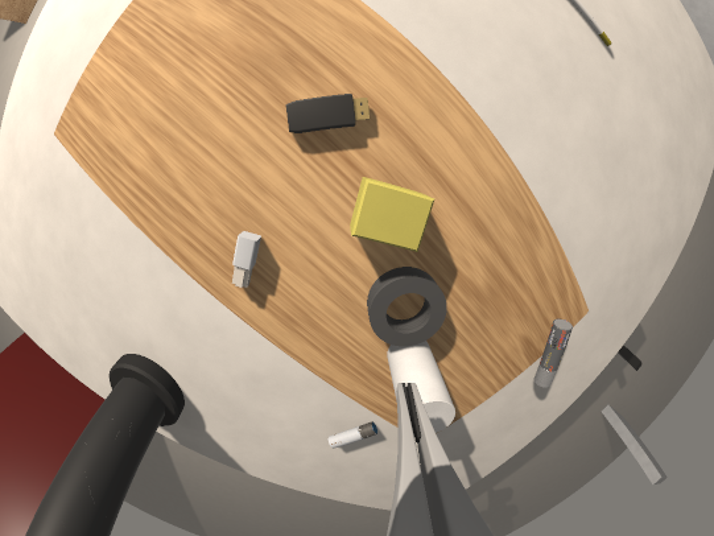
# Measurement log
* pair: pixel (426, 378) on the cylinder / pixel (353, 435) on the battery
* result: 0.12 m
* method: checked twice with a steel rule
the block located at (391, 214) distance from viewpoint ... 0.151 m
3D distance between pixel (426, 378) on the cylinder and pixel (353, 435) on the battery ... 0.12 m
